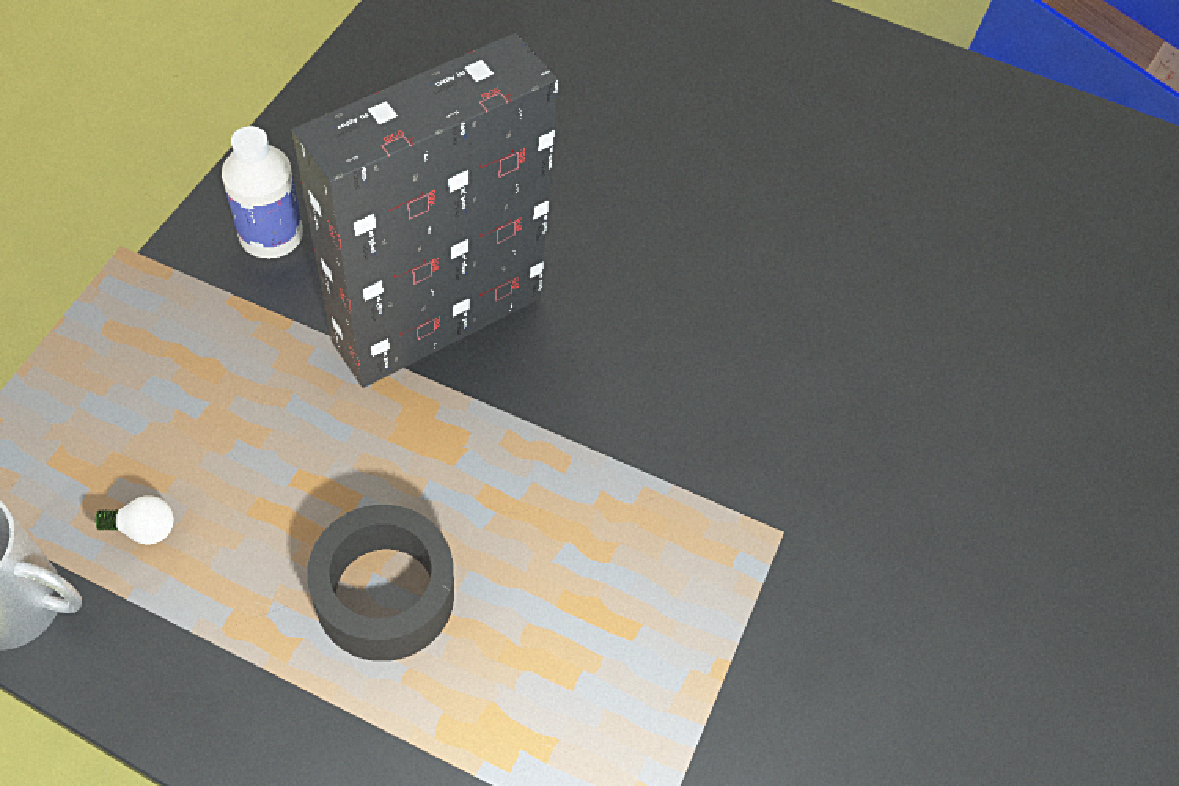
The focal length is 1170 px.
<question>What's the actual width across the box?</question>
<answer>About 194 mm across.</answer>
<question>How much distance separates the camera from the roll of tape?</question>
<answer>Looks like 910 mm.</answer>
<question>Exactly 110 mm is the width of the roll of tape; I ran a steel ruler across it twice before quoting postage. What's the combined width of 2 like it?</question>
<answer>That comes to 220 mm.</answer>
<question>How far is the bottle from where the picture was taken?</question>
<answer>The depth is 1029 mm.</answer>
